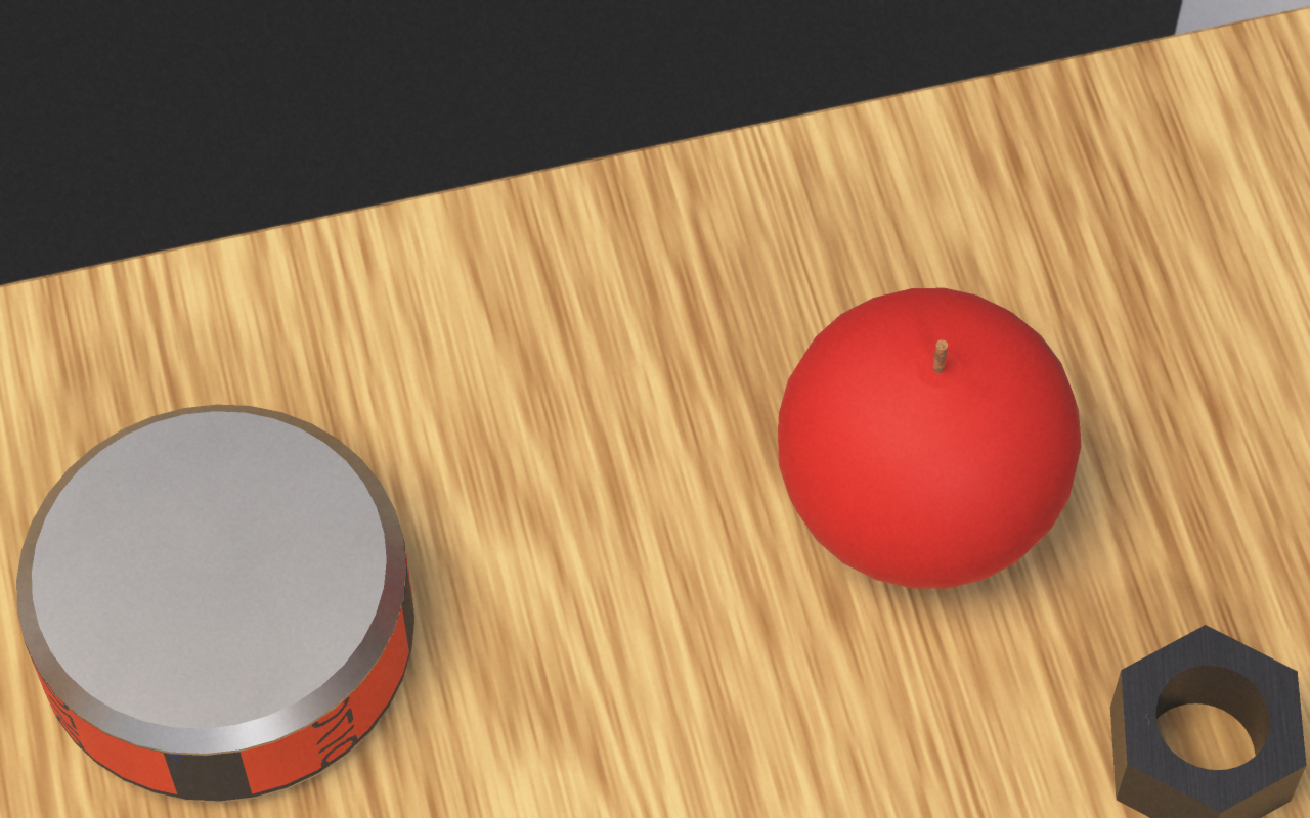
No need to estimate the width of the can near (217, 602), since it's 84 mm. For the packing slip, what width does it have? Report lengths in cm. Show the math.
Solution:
True size ≈ 8.4 cm (from the question)
No estimate is needed, so the answer is 8.4 cm.
